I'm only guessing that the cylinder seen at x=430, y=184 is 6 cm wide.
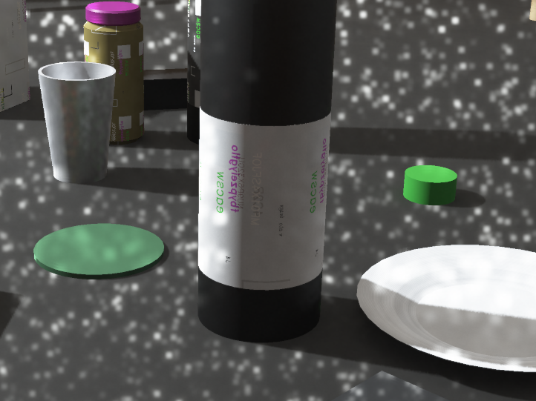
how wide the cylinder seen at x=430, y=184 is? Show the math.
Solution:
Depth ≈ 101.2 cm
Edge pixels: (404, 183), (455, 187)
Size in the image = √((455 − 404)² + (187 − 183)²) = 51 px
Focal length ≈ 1090 px
True size = depth × size in the image ÷ focal length = 101.2 × 51 ÷ 1090 = 4.7 cm
